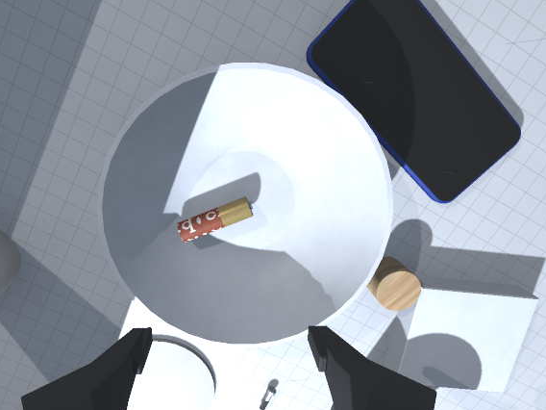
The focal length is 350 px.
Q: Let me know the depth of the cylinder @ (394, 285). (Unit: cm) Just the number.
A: 24.9
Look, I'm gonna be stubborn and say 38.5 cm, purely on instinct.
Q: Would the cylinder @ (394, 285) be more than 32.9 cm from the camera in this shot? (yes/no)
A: no
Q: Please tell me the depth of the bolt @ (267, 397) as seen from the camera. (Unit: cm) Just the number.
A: 28.4
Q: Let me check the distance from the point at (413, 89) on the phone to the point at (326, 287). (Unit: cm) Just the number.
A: 13.7
